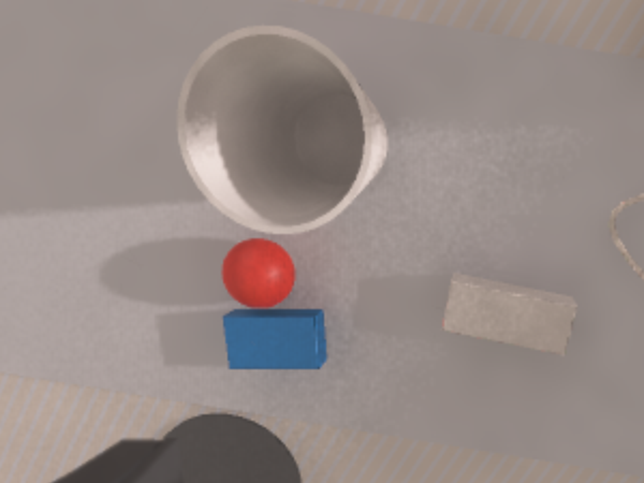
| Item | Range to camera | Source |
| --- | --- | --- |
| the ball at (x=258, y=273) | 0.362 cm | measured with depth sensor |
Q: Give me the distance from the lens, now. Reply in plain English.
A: Roughly 0.362 m. The 0.362 cm figure must have the wrong number or unit.
